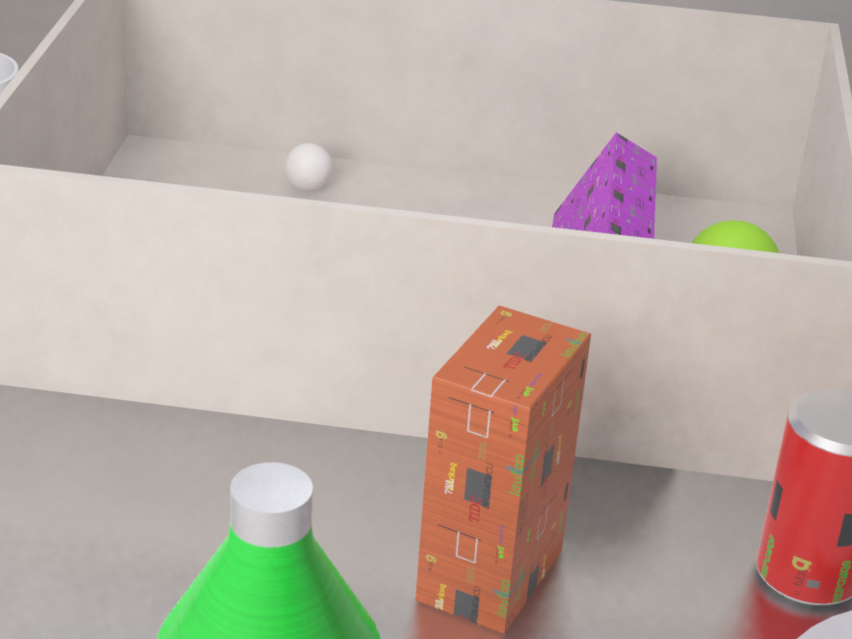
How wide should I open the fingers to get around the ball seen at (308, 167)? About 3.9 cm.
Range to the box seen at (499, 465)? About 96.9 cm.
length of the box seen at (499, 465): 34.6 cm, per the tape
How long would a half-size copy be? 17.3 cm.
